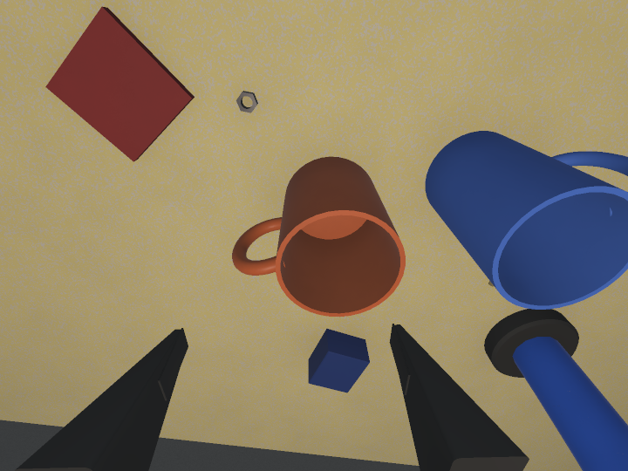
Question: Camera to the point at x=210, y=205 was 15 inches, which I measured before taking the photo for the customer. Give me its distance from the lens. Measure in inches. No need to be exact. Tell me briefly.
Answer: Depth: 15 inches.

